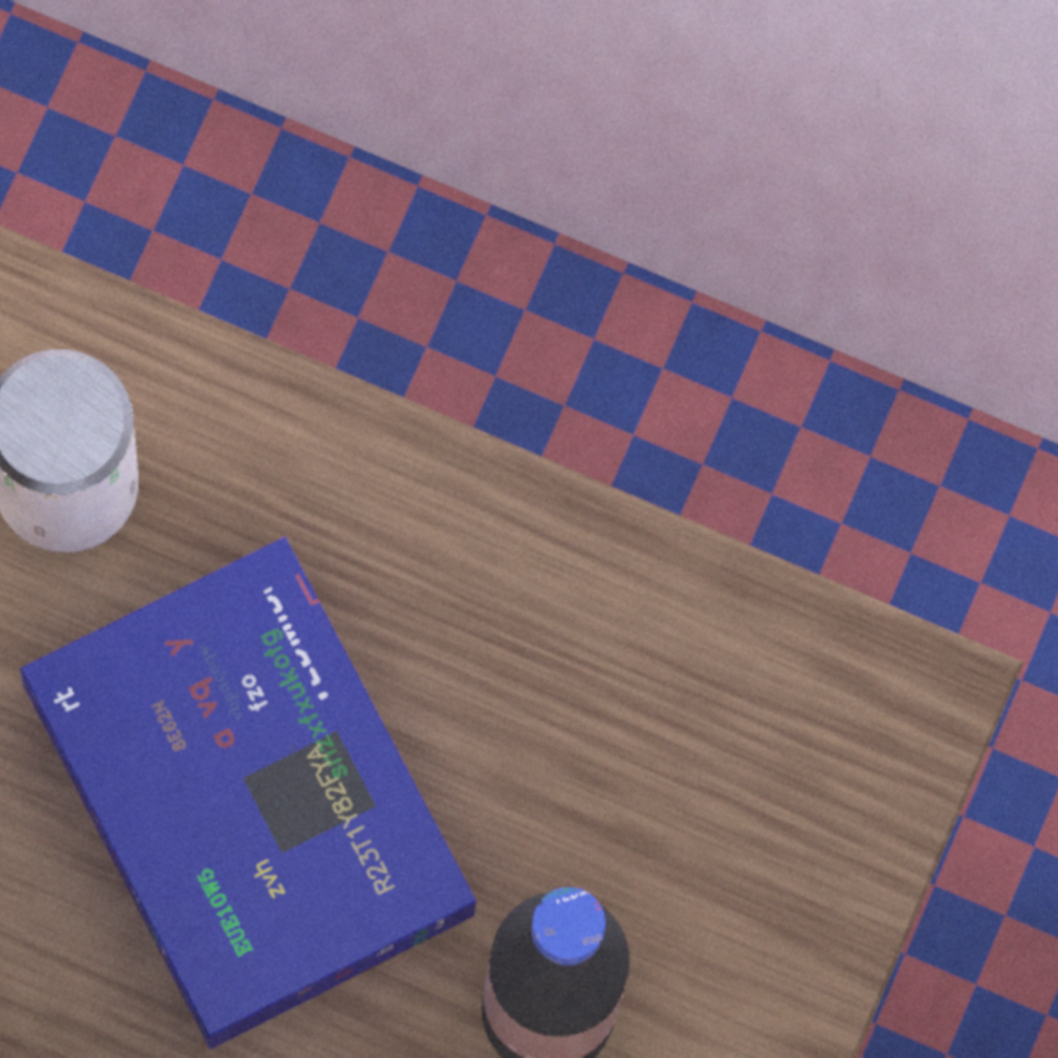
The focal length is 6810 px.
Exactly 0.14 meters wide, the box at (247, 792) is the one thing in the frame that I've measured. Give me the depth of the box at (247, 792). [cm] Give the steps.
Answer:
Real span = 14.0 cm (as stated)
Endpoints: (114, 860), (382, 723)
Span in pixels = √((382 - 114)² + (860 - 723)²) = 301 px
Distance = focal length · real span / span in pixels = 6810 · 14.0 / 301 = 316.7 cm
